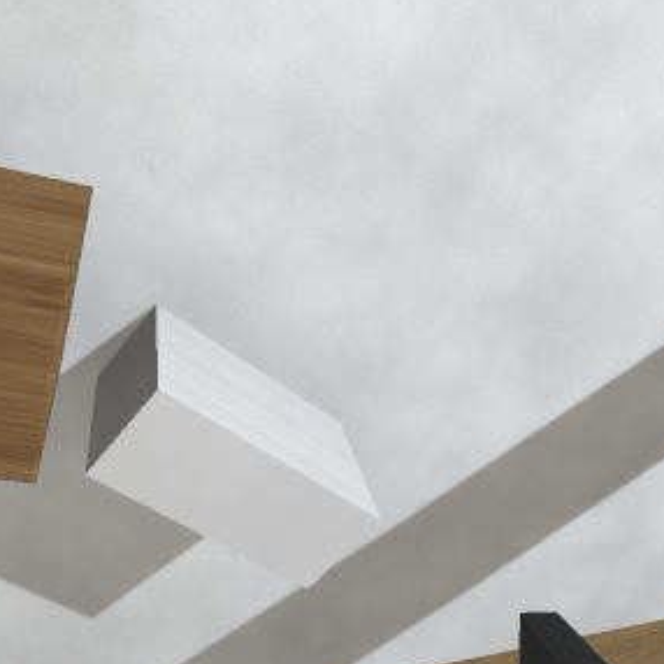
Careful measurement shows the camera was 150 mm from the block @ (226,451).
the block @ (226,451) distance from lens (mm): 150
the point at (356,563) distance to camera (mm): 231
